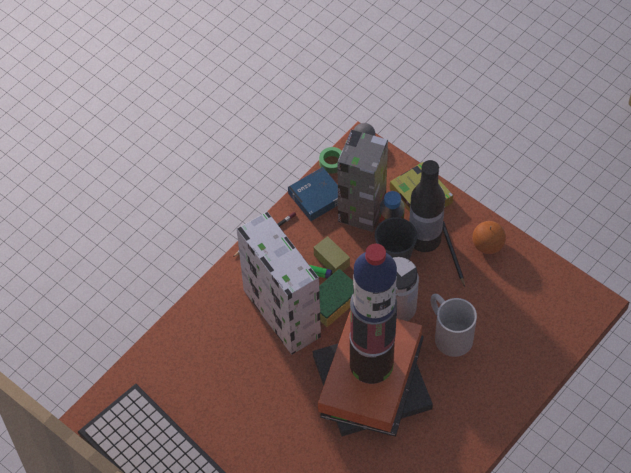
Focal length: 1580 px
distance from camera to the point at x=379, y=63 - 13.3 feet
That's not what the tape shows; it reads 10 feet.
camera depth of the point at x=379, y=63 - 10 feet
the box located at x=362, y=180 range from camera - 6.8 feet
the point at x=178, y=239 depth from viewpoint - 9.3 feet
